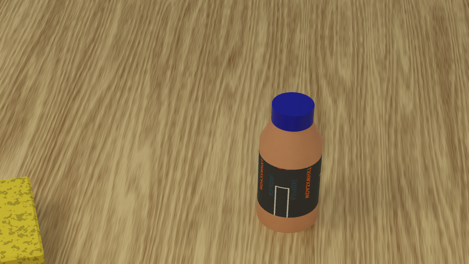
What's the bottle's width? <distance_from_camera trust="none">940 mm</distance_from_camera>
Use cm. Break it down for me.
Depth ≈ 76.8 cm
Endpoints: (258, 161), (320, 164)
Apparent size = √((320 - 258)² + (164 - 161)²) = 62 px
Focal length ≈ 1070 px
Actual size = depth × apparent size / focal length = 76.8 × 62 / 1070 = 4.5 cm
